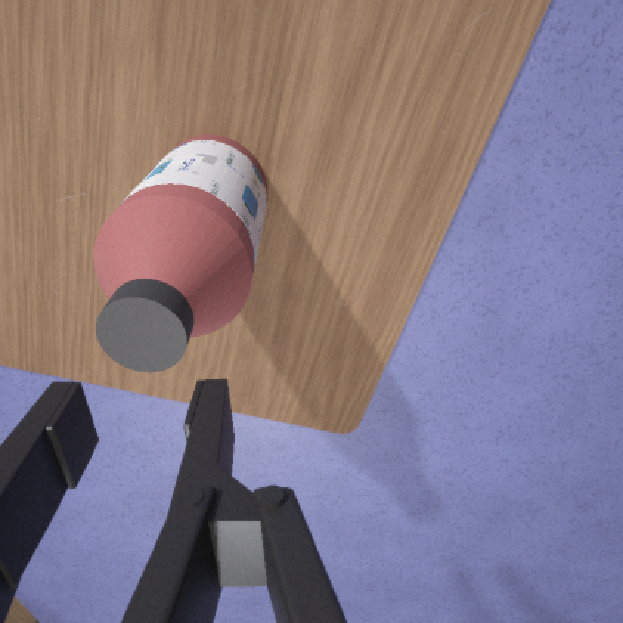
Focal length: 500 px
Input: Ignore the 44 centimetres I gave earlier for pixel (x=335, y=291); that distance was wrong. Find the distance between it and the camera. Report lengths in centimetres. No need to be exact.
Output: 34 centimetres
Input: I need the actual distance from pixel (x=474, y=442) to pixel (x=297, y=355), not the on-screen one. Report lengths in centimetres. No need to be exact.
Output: 17 centimetres
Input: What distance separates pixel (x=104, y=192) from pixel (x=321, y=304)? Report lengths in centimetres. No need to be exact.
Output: 15 centimetres
